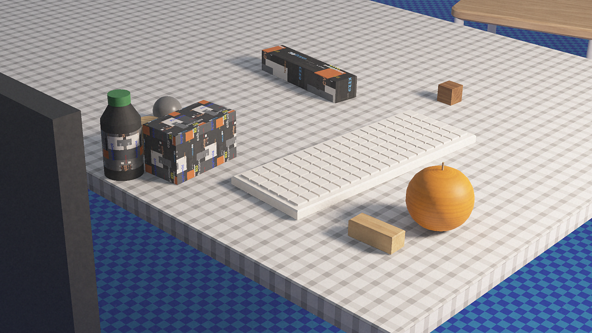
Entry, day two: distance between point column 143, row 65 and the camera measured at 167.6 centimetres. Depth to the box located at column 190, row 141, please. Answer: 125.8 centimetres from the camera.
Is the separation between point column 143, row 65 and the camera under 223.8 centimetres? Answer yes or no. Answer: Yes
